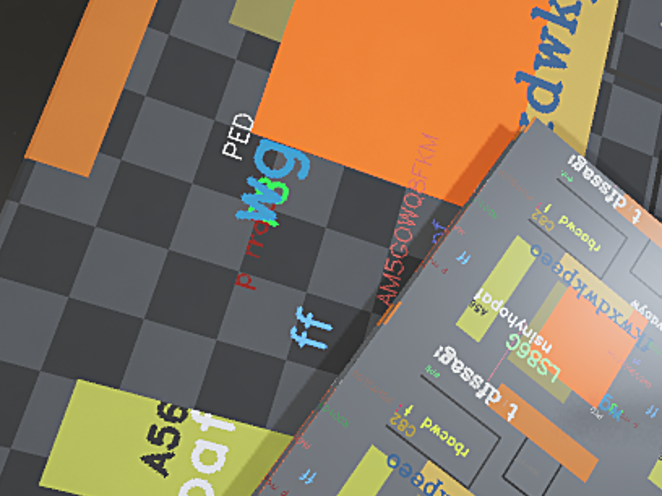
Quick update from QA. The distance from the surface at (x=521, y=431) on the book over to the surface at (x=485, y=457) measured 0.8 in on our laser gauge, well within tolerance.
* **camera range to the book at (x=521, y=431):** 10.5 in
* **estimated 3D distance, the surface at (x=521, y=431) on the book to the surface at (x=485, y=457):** 0.8 in
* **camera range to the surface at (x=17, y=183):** 10.3 in
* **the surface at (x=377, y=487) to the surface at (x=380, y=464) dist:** 0.4 in
